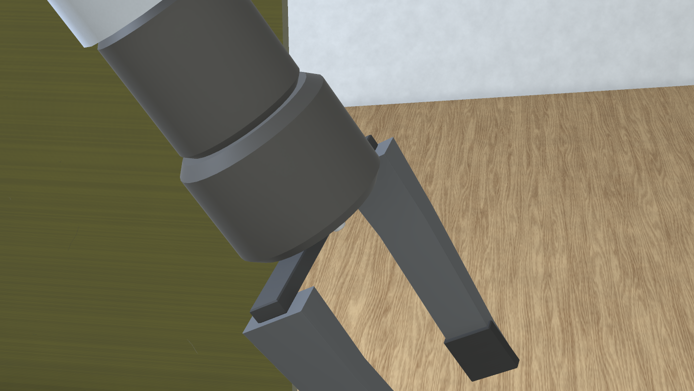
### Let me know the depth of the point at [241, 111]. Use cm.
37.8

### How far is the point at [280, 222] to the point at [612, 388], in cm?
187.5

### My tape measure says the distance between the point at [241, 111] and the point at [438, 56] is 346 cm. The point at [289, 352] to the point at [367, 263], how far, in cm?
228.4

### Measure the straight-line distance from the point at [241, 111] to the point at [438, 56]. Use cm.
346

